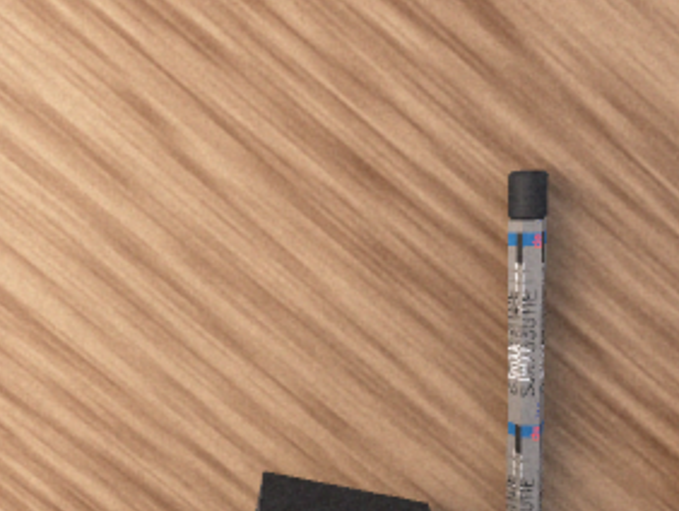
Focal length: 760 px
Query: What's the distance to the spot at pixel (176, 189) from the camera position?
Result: 223 millimetres
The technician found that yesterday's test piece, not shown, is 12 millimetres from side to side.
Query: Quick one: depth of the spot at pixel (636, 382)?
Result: 238 millimetres
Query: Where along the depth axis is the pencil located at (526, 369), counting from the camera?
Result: 226 millimetres
